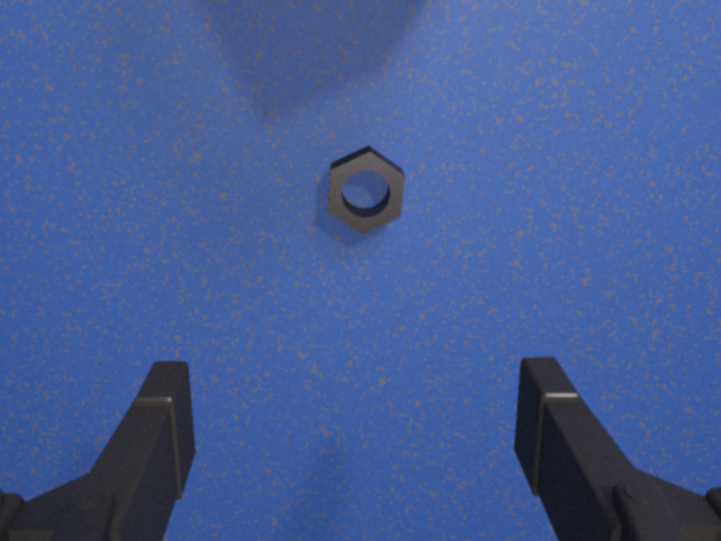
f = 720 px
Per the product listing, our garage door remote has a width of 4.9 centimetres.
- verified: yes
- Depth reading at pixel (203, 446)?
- About 29.6 centimetres.
